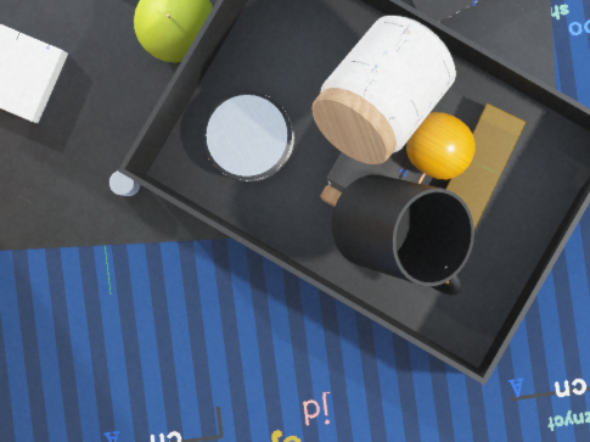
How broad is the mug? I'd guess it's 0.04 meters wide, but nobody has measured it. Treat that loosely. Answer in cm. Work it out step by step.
Distance from the camera ≈ 137.4 cm
Edge pixels: (389, 274), (419, 184)
Apparent size = √((419 - 389)² + (274 - 184)²) = 95 px
Focal length ≈ 1600 px
Actual size = distance from the camera × apparent size / focal length = 137.4 × 95 / 1600 = 8.2 cm
